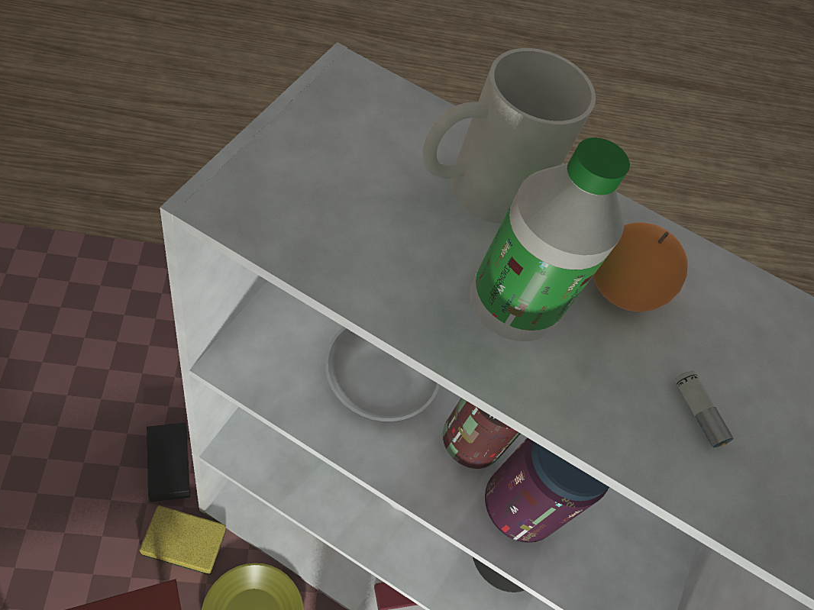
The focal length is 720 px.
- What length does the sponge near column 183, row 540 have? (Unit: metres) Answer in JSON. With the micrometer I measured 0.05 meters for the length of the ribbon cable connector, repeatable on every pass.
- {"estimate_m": 0.11}
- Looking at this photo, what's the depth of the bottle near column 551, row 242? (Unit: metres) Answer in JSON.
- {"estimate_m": 0.41}
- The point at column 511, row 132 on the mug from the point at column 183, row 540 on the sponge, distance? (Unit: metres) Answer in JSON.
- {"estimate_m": 0.83}
